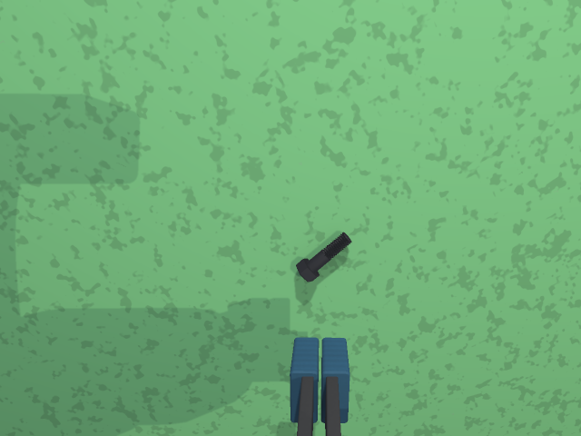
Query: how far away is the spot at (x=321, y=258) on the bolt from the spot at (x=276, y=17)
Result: Roughly 3.7 inches.
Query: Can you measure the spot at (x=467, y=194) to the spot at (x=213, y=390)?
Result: Roughly 6 inches.
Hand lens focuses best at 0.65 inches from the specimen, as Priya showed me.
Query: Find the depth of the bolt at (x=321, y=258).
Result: Roughly 5.7 inches.
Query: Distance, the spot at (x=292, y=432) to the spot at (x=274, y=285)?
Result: Roughly 3.5 inches.
